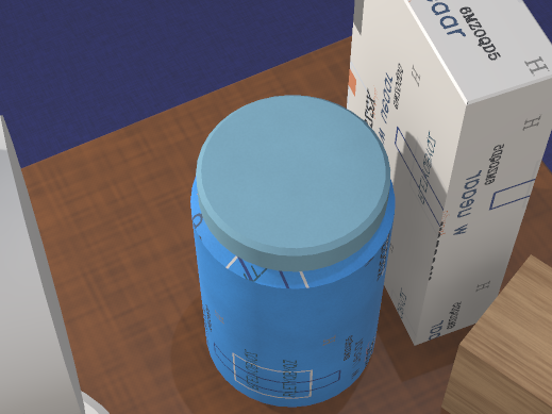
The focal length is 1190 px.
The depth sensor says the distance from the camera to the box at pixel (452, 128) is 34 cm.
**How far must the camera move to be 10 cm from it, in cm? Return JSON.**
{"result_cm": 24}

